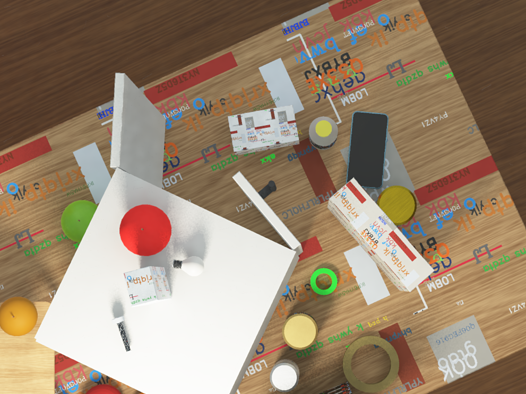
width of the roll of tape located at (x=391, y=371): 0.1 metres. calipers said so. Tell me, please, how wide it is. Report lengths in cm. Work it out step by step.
Real size = 10.0 cm (as stated)
So the width is 10.0 cm.
